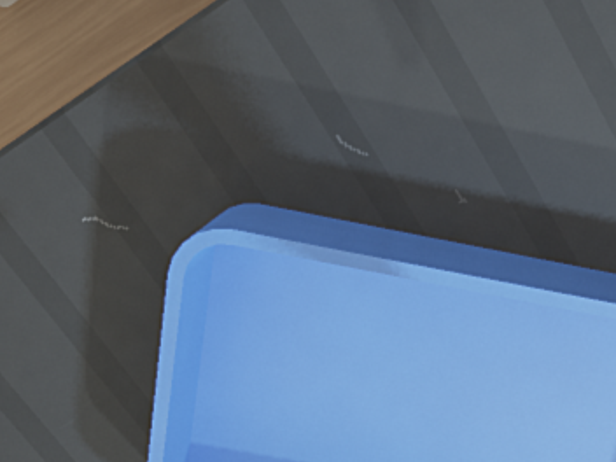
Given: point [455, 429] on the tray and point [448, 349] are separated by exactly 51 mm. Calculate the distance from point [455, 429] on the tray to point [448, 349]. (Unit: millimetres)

51 mm

